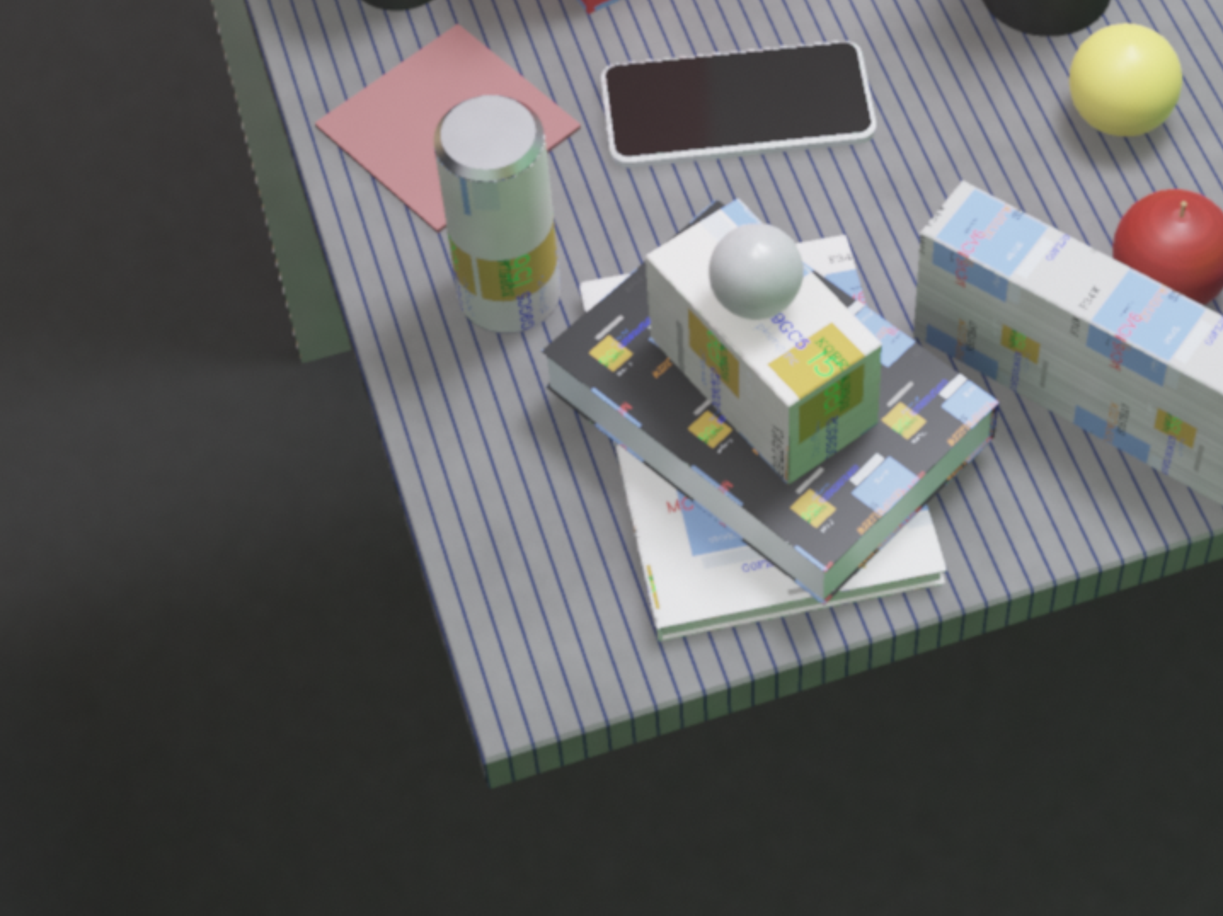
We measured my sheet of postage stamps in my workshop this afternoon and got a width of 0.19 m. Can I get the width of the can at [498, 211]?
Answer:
For the can at [498, 211], the width is 0.05 m.
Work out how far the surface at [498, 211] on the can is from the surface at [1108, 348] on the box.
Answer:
The segment joining the surface at [498, 211] on the can and the surface at [1108, 348] on the box has a length of 0.3 m.
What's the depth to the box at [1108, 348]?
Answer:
In camera coordinates, the box at [1108, 348] has a depth of 1.3 m.
